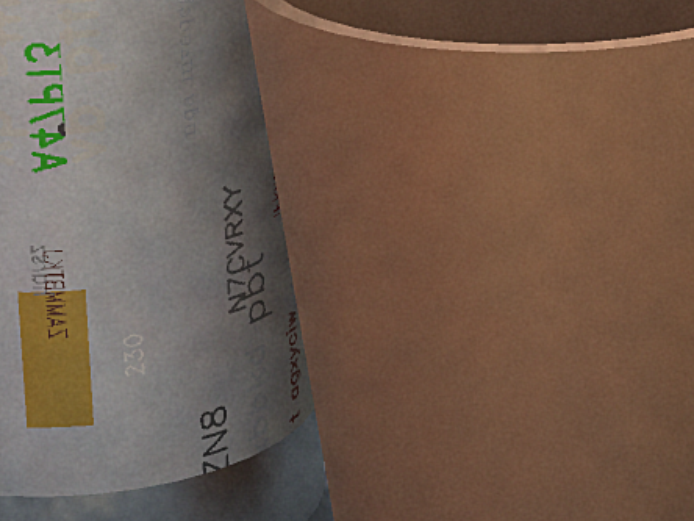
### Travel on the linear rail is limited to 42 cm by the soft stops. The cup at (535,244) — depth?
38.9 cm

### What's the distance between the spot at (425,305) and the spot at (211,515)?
6.4 cm

